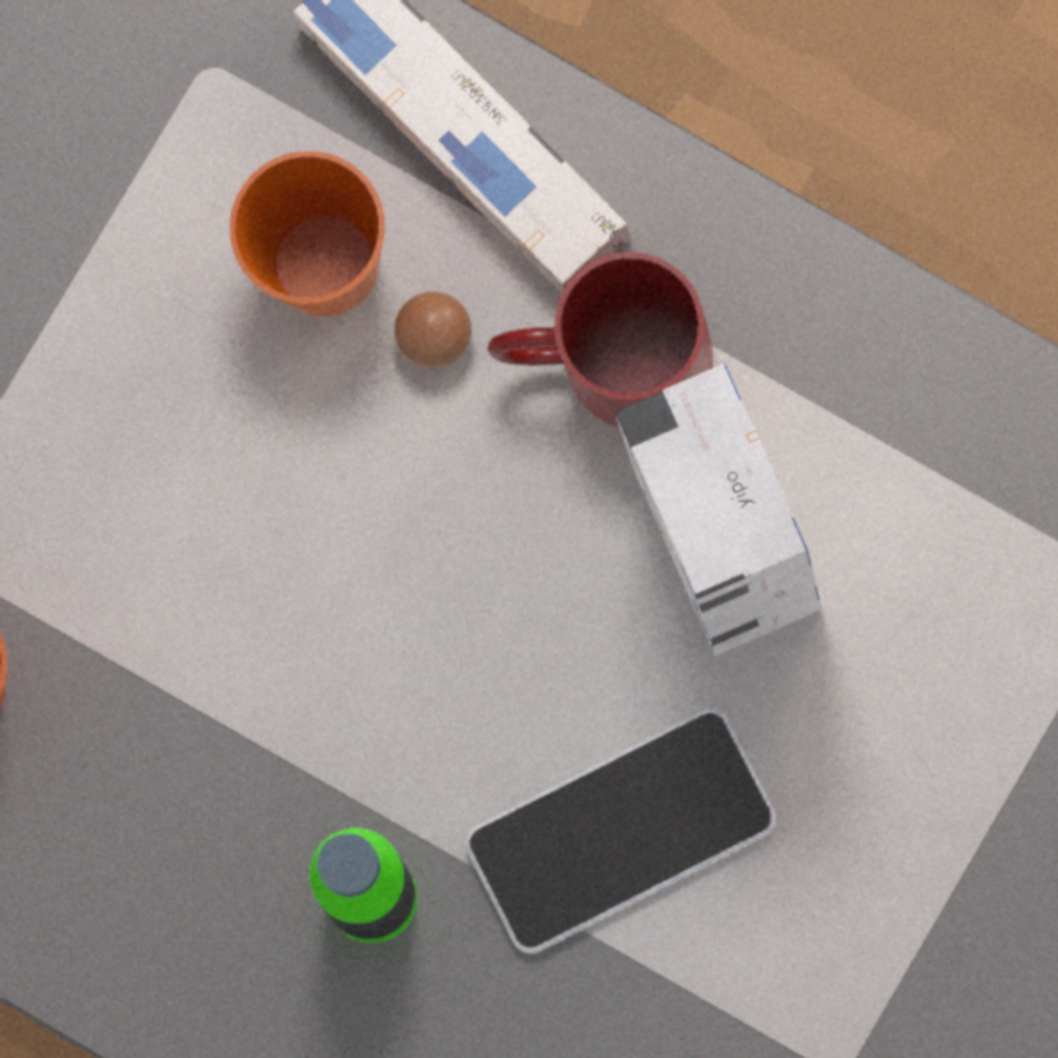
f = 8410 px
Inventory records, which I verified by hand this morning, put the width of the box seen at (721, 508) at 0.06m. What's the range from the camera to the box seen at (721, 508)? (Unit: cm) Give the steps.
Real span ≈ 6.0 cm (given)
Edges: (663, 534), (778, 483)
Span in the image = √((778 - 663)² + (534 - 483)²) = 126 px
Depth = focal length × real span / span in the image = 8410 × 6.0 / 126 = 400.5 cm
